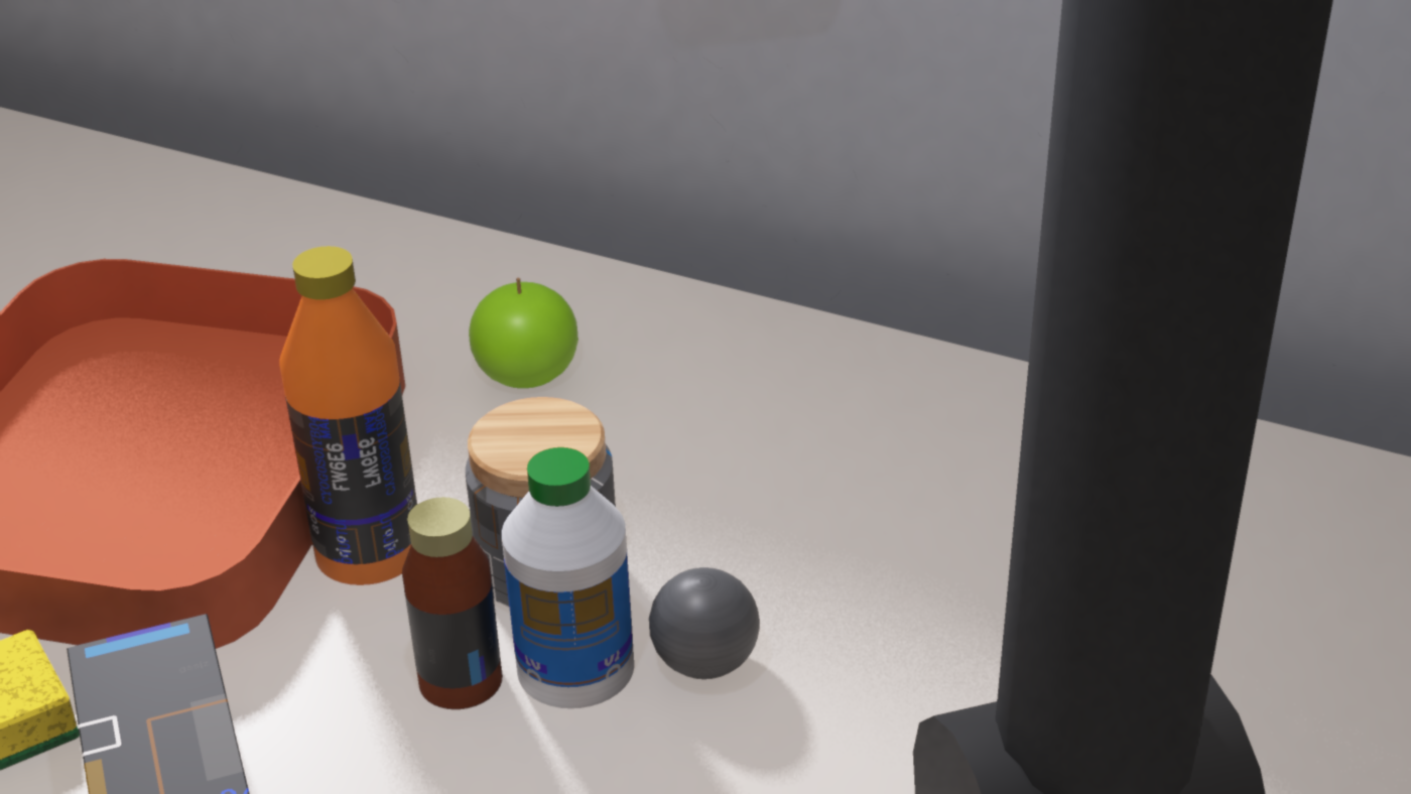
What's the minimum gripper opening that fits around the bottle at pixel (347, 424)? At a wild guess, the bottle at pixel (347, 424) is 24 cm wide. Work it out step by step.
Depth ≈ 107.0 cm
Opposite edges: (290, 424), (404, 405)
Size in pixels = √((404 - 290)² + (424 - 405)²) = 116 px
Focal length ≈ 2050 px
Actual size = depth · size in pixels / focal length = 107.0 · 116 / 2050 = 6.1 cm
